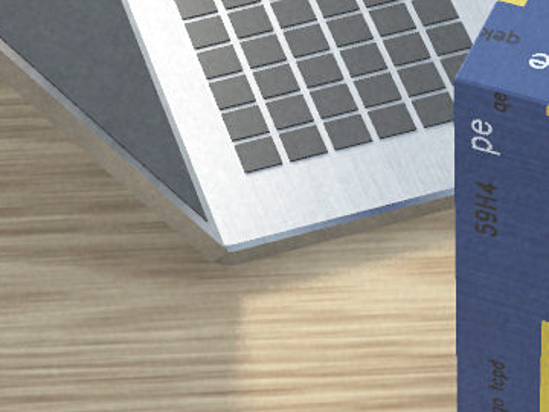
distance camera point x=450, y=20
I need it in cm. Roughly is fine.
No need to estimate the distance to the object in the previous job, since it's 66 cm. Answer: 119
